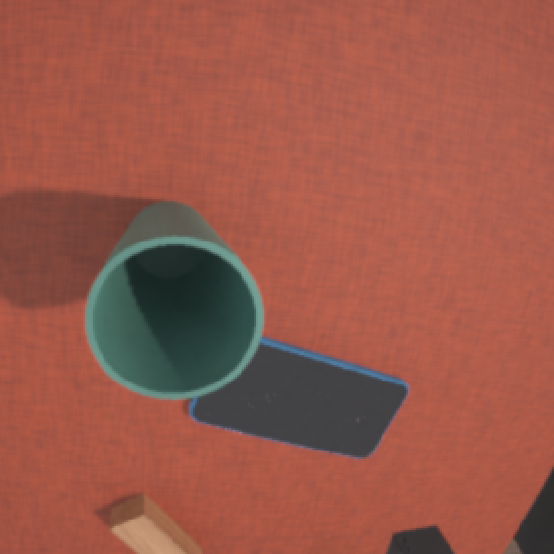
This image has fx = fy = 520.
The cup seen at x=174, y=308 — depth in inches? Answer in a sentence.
The cup seen at x=174, y=308 sits 10 in from the camera.
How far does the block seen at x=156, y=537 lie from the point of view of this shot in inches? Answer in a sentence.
The depth at the block seen at x=156, y=537 is 13 in.
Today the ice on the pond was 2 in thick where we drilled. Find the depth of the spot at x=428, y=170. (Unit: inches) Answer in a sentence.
In camera coordinates, the spot at x=428, y=170 has a depth of 12 in.
